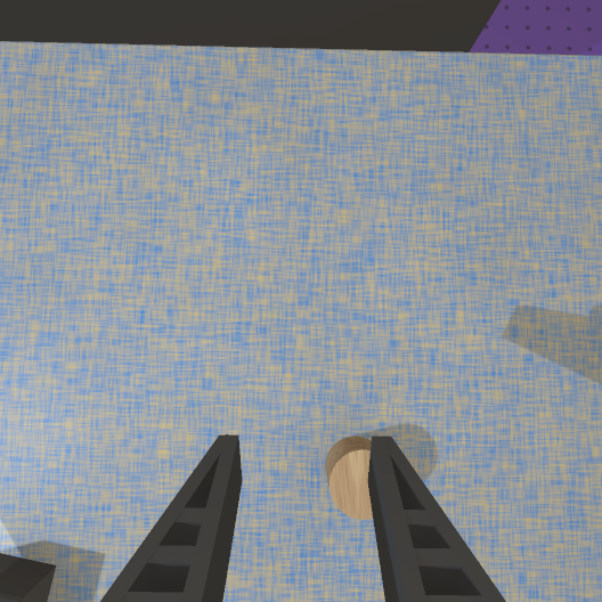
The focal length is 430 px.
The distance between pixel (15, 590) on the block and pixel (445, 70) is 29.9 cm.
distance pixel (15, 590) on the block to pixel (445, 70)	29.9 cm.
